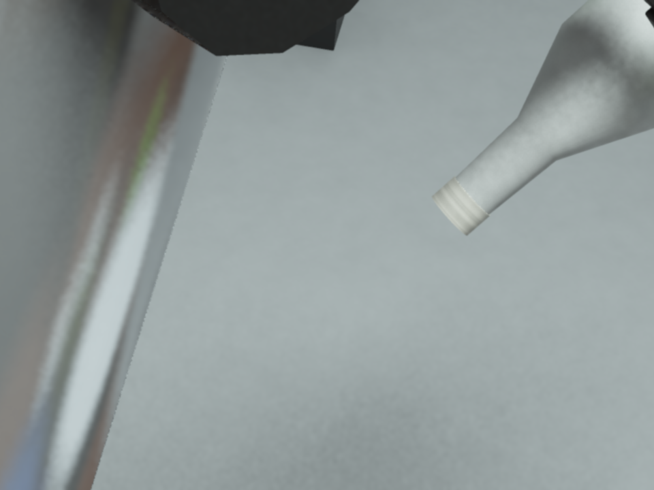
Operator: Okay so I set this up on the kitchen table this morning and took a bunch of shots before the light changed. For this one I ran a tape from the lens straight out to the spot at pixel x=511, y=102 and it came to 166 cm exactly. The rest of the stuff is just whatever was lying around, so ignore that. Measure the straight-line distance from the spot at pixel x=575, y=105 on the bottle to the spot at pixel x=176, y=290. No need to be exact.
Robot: ~95 cm
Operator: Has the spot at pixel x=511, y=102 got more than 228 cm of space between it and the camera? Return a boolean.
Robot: false
